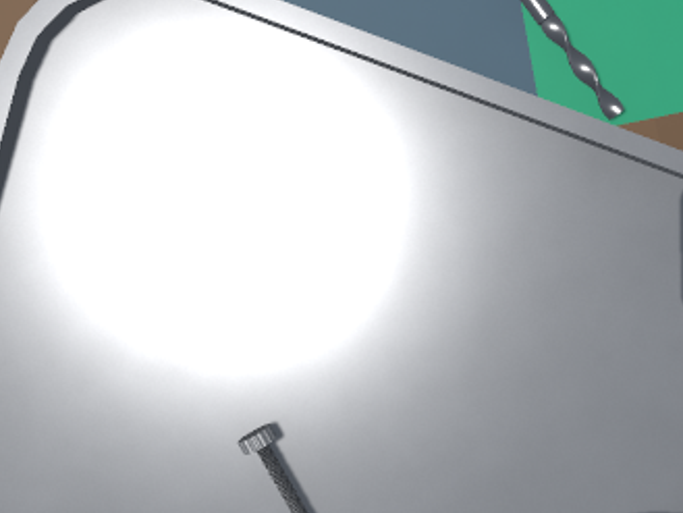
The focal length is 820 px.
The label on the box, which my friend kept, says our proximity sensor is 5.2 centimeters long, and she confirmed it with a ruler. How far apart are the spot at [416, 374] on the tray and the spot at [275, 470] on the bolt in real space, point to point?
5.5 centimeters.
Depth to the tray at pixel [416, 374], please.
26.5 centimeters.
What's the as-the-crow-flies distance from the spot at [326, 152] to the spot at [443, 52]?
4.8 centimeters.
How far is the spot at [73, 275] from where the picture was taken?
27.2 centimeters.
